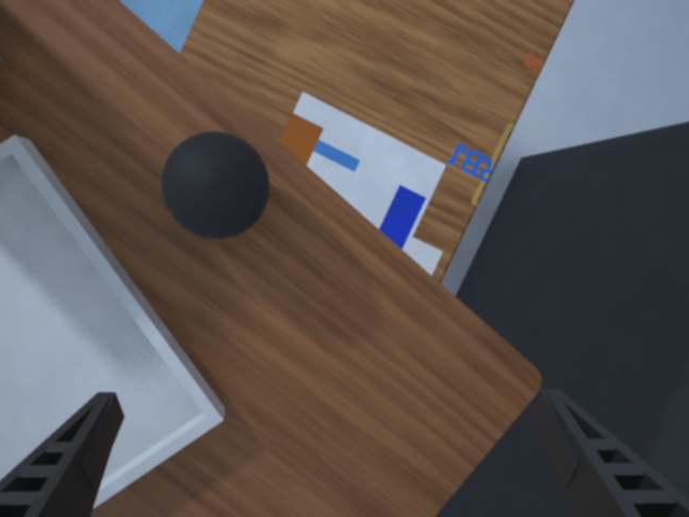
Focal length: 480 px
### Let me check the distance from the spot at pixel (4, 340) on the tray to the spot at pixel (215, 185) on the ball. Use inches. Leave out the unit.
5.2

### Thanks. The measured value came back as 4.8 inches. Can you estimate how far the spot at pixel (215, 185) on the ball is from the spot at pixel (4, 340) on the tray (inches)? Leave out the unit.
4.8

